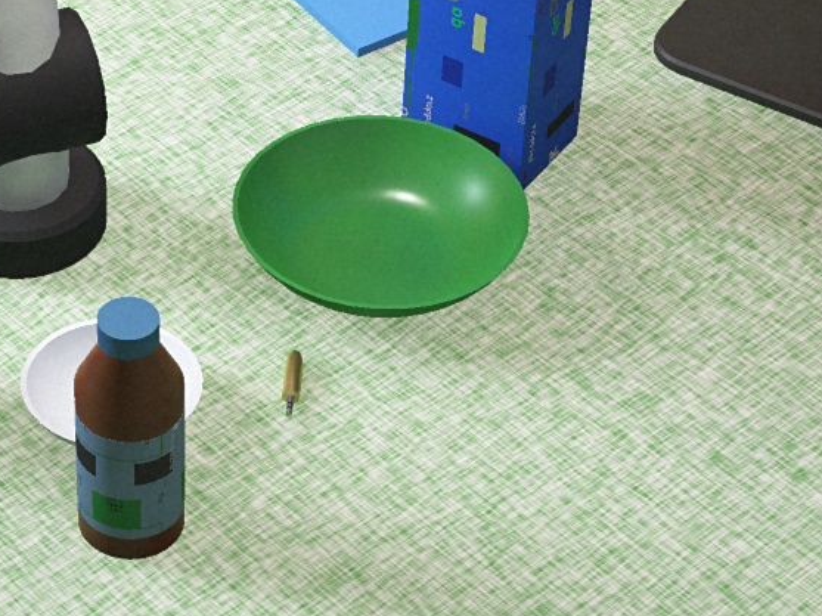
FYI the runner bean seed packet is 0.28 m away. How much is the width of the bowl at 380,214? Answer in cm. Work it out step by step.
Depth ≈ 155.3 cm
Endpoints: (233, 216), (529, 216)
Apparent size = 529 − 233 = 296 px
Focal length ≈ 2830 px
Physical size = depth × apparent size / focal length = 155.3 × 296 / 2830 = 16.2 cm
